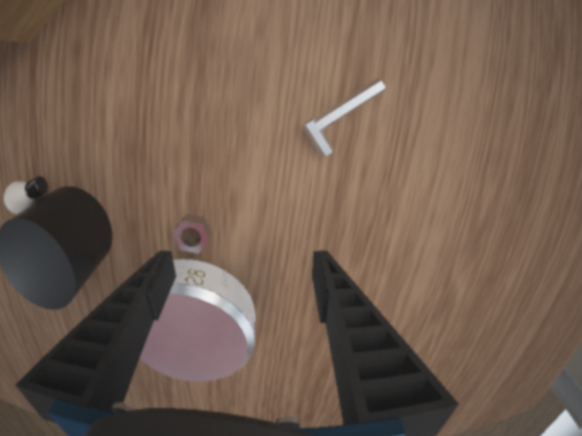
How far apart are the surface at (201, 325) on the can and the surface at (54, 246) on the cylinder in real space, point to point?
92 millimetres
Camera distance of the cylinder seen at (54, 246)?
127 millimetres
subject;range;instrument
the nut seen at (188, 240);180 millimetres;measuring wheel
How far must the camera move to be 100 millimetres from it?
80 millimetres
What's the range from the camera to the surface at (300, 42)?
147 millimetres
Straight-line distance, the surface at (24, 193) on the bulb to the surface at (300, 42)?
182 millimetres
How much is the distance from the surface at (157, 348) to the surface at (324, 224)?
128 millimetres
